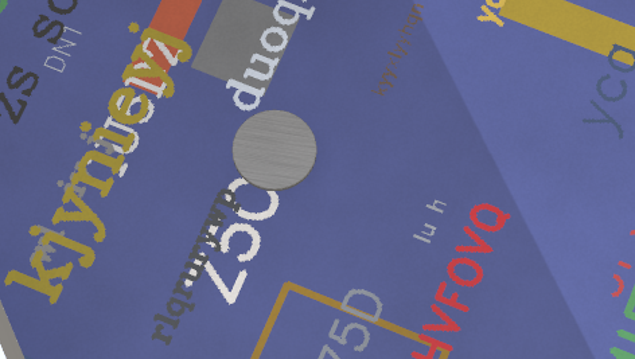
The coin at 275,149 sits 632 mm from the camera.
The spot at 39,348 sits 615 mm from the camera.
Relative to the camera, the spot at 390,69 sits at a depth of 643 mm.
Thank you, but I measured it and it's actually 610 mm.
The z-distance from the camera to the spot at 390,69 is 610 mm.
